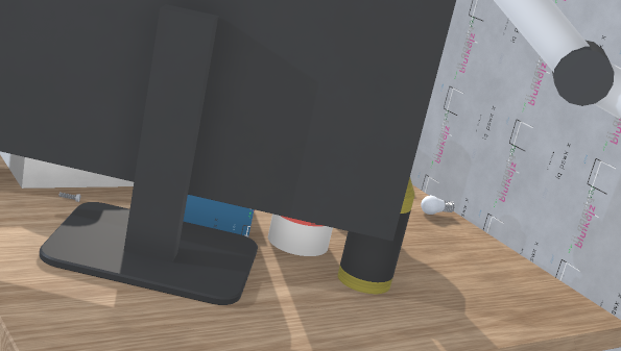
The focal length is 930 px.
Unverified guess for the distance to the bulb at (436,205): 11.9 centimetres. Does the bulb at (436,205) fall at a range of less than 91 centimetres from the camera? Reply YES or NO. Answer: NO
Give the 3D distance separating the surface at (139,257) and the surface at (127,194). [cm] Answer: ~19.8 centimetres
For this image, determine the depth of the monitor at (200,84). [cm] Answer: ~94.1 centimetres
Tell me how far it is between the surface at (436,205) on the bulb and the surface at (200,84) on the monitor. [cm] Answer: ~50 centimetres
